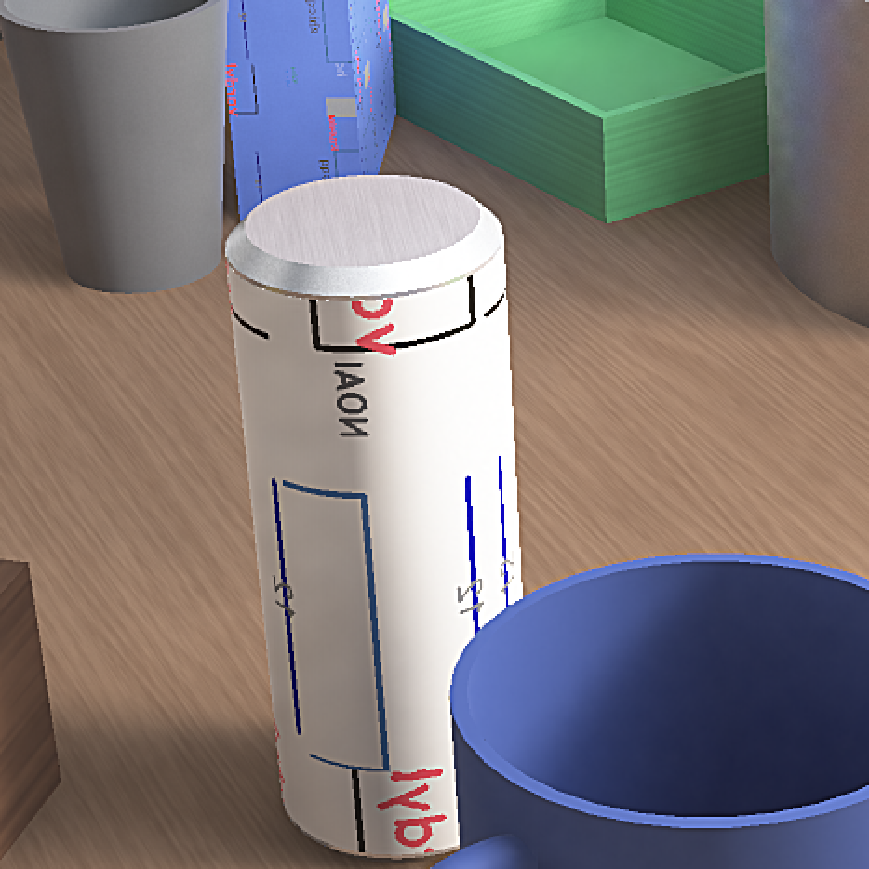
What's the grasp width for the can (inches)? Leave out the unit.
2

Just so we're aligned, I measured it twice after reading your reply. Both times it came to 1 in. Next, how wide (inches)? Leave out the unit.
1

